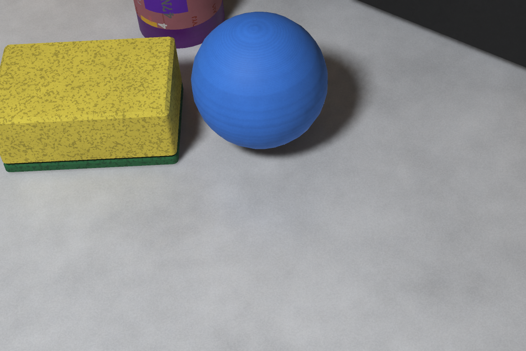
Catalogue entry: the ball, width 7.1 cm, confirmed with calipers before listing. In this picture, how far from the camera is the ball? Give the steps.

Actual span ≈ 7.1 cm (as stated)
Edges: (191, 80), (327, 80)
Span in pixels = 327 - 191 = 136 px
Focal length ≈ 1050 px
Distance from the camera = focal length * actual span / span in pixels = 1050 * 7.1 / 136 = 54.8 cm
